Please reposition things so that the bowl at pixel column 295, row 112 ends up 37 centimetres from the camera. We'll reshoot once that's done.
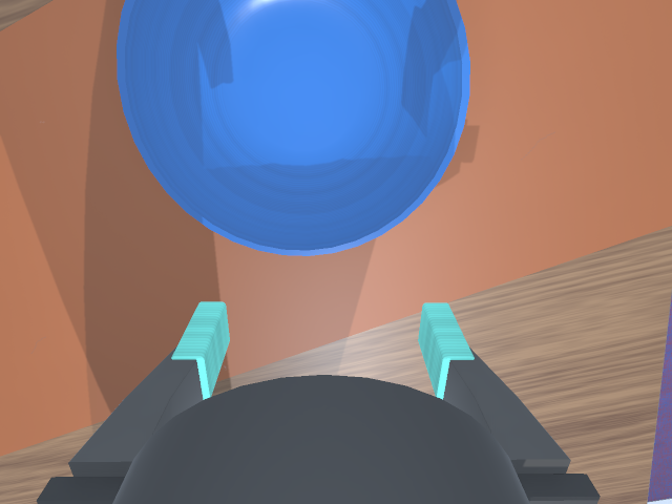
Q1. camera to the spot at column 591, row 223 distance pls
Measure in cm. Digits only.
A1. 22.7

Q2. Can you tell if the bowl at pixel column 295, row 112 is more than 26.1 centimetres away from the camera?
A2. no

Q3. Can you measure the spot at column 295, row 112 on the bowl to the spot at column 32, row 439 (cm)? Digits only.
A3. 31.1

